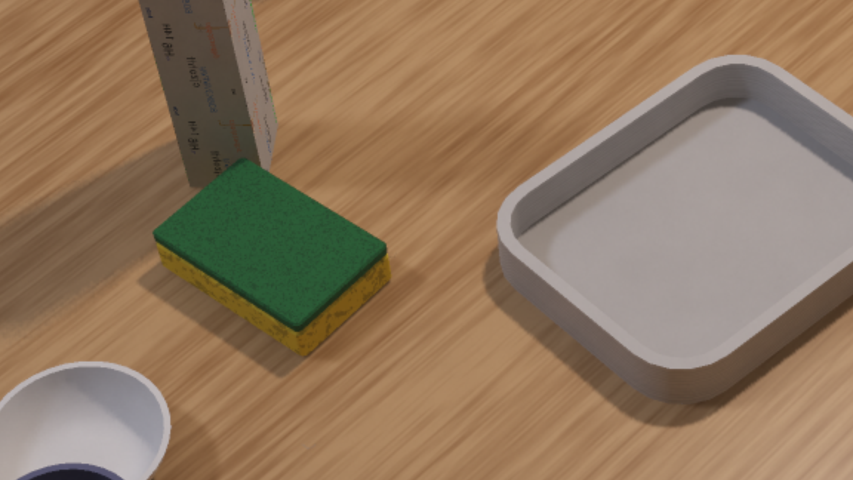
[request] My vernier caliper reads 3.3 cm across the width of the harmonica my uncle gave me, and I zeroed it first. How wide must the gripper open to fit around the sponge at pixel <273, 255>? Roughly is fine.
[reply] approx. 7 cm
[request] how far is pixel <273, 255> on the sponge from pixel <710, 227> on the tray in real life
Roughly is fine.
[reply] approx. 21 cm
